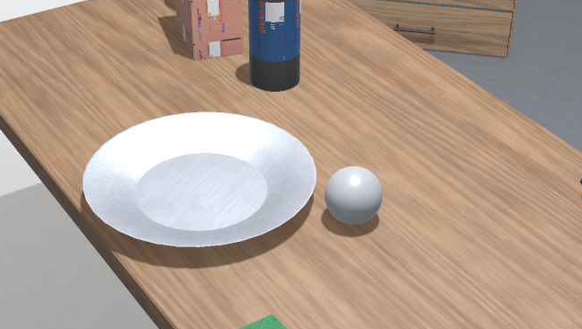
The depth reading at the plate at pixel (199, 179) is 1.08 metres.
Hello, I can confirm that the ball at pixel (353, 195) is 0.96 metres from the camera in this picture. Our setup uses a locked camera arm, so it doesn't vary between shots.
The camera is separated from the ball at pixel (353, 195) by 0.96 metres.
